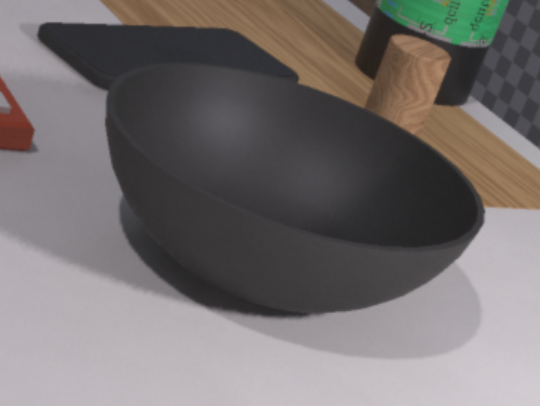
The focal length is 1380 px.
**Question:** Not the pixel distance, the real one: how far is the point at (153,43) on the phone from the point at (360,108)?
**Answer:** 178 millimetres

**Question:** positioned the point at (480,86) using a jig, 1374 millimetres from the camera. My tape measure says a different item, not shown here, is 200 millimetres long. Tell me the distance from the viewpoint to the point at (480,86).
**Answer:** 1374 millimetres

